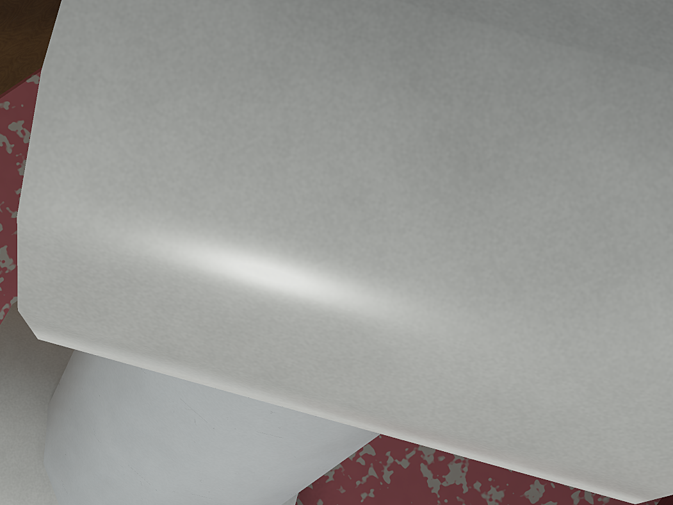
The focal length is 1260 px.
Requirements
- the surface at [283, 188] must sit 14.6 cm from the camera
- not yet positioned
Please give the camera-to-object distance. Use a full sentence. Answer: The distance between the lens and the surface at [283, 188] is 18.5 cm.
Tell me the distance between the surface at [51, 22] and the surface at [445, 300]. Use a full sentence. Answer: Measured point to point, the surface at [51, 22] and the surface at [445, 300] are 83.2 cm apart.
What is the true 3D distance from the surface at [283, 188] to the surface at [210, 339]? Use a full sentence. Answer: The direct distance between the surface at [283, 188] and the surface at [210, 339] works out to 3.3 cm.
